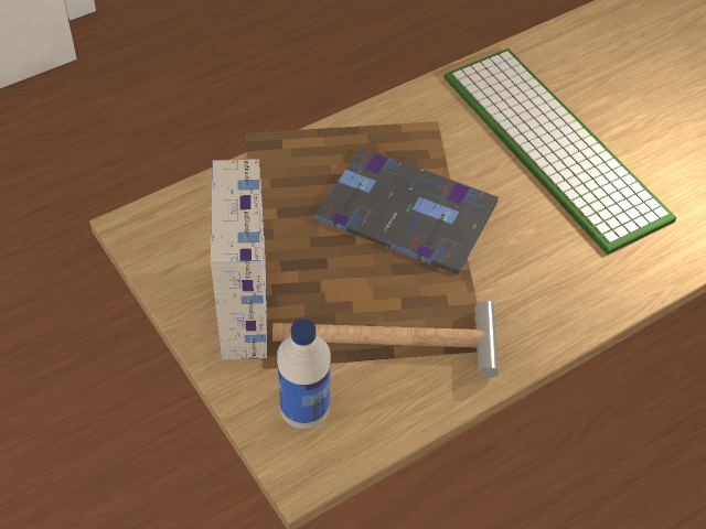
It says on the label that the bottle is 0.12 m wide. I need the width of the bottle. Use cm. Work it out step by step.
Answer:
Actual size = 12.0 cm, as given
So the width is 12.0 cm.
